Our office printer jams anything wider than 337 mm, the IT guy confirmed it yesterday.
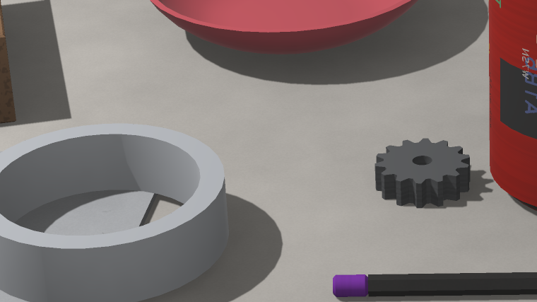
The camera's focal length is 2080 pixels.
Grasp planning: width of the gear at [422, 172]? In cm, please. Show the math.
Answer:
Distance from the camera ≈ 78.1 cm
Endpoints: (375, 173), (469, 173)
Size in pixels = 469 - 375 = 94 px
Physical size = distance from the camera * size in pixels / focal length = 78.1 * 94 / 2080 = 3.5 cm
